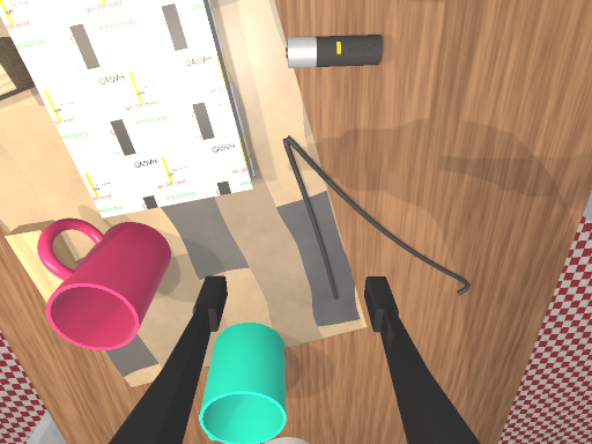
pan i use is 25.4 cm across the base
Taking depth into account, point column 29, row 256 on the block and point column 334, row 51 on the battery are 32.4 cm apart.
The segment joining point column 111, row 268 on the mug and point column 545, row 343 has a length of 207.5 cm.
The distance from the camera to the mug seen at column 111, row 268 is 27.7 cm.
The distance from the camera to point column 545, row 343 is 174 cm.
